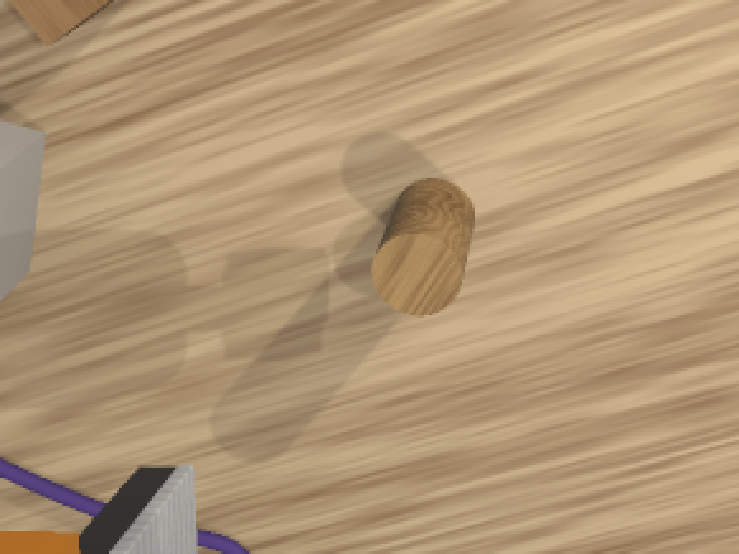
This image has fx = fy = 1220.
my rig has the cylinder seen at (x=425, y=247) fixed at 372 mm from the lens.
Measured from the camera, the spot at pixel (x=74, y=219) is 442 mm away.
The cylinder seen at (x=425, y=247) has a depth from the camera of 372 mm.
